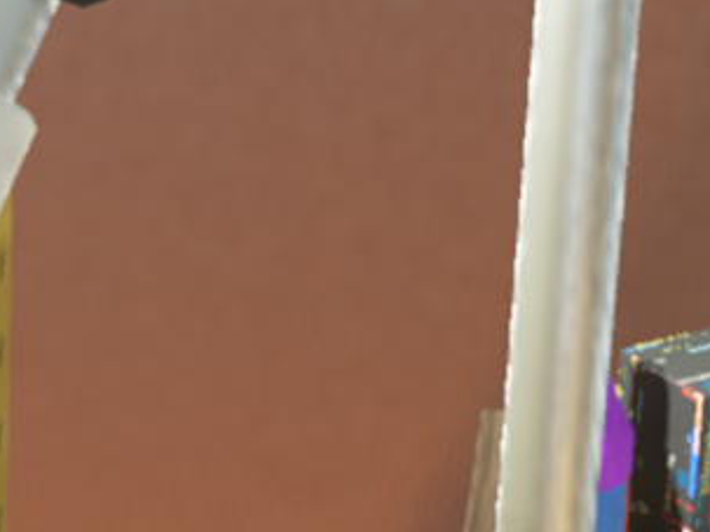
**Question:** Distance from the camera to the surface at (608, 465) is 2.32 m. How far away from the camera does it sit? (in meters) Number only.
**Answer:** 2.32

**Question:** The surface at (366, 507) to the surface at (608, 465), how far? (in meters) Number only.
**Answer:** 1.69

